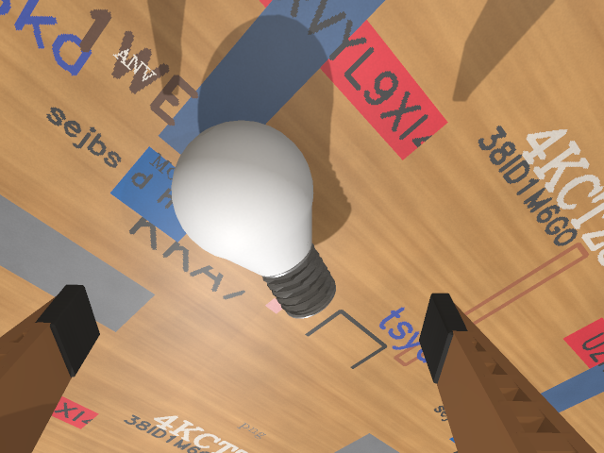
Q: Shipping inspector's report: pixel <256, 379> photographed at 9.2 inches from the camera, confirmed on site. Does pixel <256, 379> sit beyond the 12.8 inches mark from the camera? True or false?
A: False.
